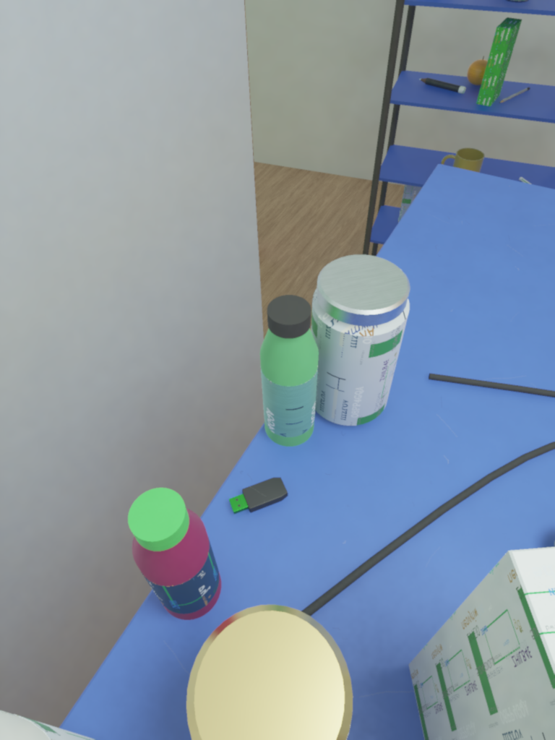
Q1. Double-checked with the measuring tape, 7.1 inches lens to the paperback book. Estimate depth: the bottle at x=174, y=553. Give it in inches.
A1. 10.7 inches

